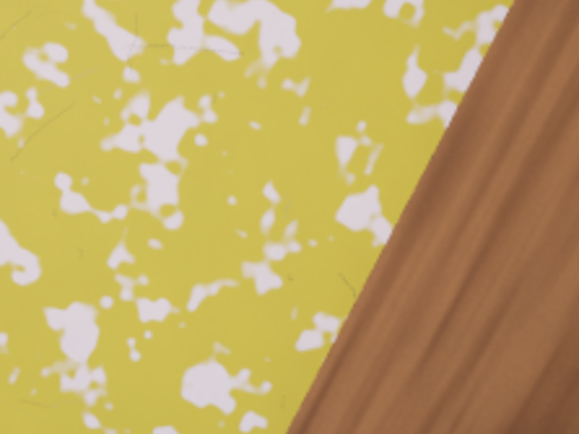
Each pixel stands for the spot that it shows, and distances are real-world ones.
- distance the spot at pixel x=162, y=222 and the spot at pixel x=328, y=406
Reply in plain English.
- Roughly 5.2cm in a straight line.
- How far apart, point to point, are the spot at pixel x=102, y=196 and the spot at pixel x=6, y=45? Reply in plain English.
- roughly 3.6cm
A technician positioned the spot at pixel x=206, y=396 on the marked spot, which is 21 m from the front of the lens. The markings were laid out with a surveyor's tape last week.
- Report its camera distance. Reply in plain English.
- It looks closer to 21cm, so I'd double-check that 21 m.
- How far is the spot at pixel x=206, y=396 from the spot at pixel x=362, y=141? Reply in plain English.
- It's about 6.4cm.
